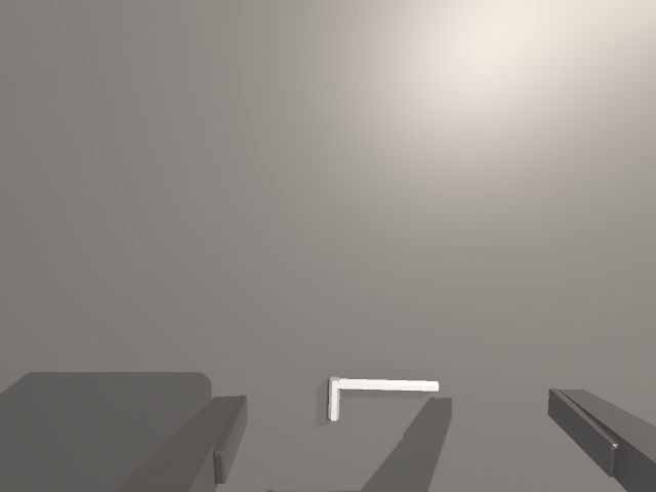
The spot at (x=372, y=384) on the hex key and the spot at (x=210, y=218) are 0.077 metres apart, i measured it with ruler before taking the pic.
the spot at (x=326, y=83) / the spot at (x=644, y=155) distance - 0.105 metres
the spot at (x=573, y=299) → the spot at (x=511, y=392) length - 0.038 metres
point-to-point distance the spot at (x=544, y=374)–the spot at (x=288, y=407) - 0.089 metres
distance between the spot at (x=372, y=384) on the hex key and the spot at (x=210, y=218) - 0.077 metres
